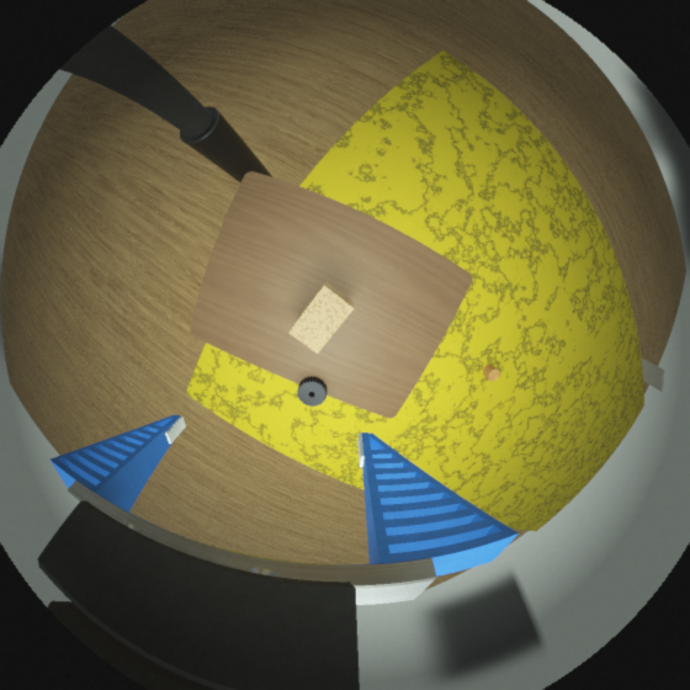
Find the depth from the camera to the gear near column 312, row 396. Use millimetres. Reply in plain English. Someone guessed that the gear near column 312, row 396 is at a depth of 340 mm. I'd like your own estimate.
The camera is separated from the gear near column 312, row 396 by 451 mm.

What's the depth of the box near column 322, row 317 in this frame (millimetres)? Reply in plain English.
In camera coordinates, the box near column 322, row 317 has a depth of 341 mm.

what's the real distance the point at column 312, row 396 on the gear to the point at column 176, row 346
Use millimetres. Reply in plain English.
The segment joining the point at column 312, row 396 on the gear and the point at column 176, row 346 has a length of 1246 mm.

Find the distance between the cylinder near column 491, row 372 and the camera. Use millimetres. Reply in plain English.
Measured from the camera, the cylinder near column 491, row 372 is 443 mm away.

